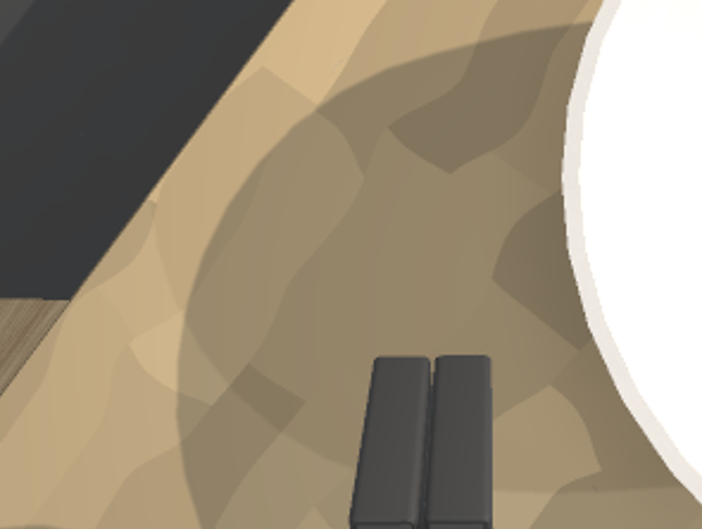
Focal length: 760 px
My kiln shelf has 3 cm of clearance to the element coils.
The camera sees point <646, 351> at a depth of 13 cm.
